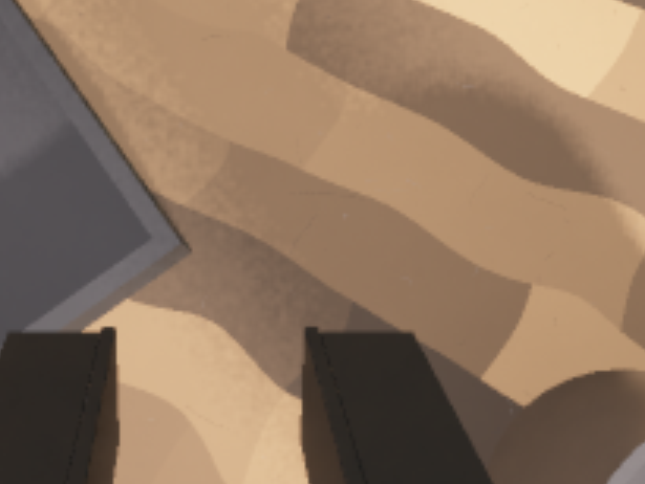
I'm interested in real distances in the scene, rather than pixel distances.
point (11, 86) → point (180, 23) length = 0.061 m
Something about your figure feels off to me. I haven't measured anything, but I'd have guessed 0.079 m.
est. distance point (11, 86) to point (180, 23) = 0.061 m
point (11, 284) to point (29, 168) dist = 0.038 m
